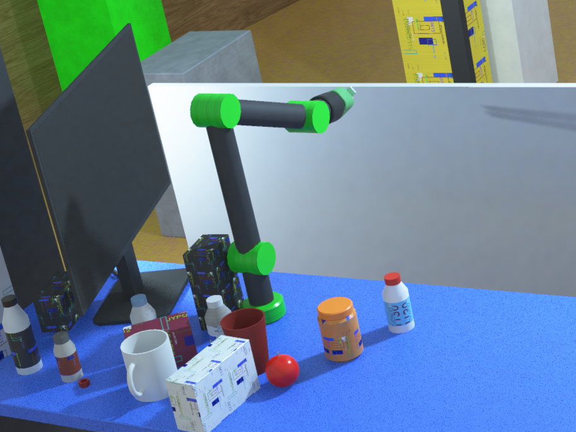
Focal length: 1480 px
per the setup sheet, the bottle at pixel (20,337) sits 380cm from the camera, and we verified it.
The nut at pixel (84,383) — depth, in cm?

approx. 371 centimetres

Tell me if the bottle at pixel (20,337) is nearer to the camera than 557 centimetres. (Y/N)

Y

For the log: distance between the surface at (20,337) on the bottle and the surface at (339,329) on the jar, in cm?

approx. 86 centimetres

